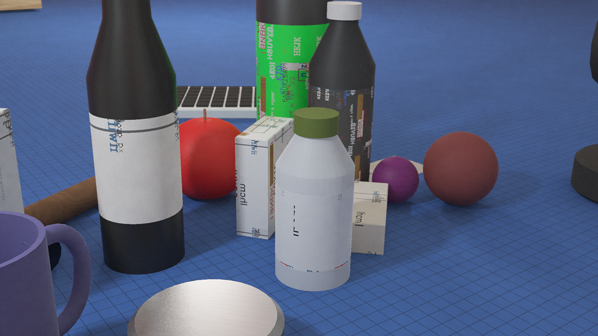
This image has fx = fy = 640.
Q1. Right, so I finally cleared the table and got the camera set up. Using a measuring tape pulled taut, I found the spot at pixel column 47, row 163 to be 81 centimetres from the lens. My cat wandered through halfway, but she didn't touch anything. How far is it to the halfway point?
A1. 40.5 centimetres

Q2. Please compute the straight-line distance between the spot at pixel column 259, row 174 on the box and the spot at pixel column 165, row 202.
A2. ~9.6 centimetres

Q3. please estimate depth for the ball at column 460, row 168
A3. ~66 centimetres

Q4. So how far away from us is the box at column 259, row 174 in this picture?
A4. ~59.7 centimetres

